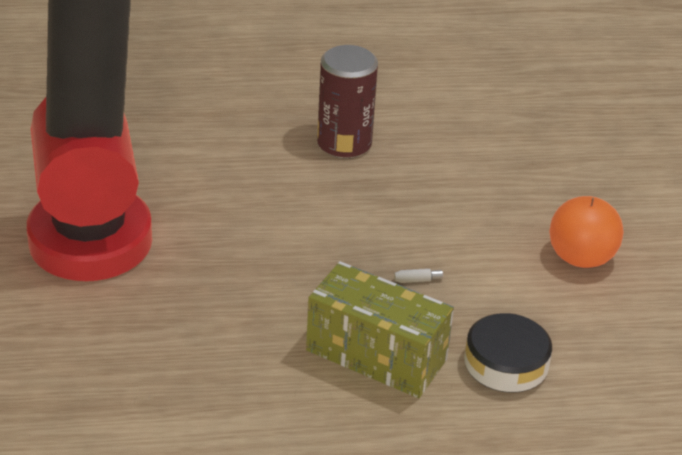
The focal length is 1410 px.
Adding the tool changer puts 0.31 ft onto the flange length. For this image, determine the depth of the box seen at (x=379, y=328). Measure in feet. 4.4 ft.
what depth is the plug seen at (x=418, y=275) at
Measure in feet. 4.9 ft.
